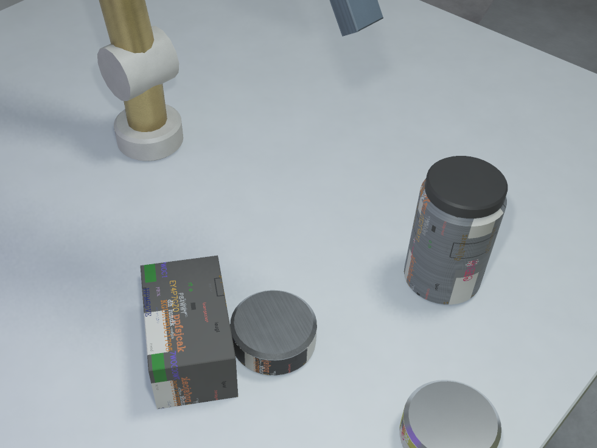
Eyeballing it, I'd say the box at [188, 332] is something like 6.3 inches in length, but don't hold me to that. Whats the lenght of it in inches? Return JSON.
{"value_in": 5.5}

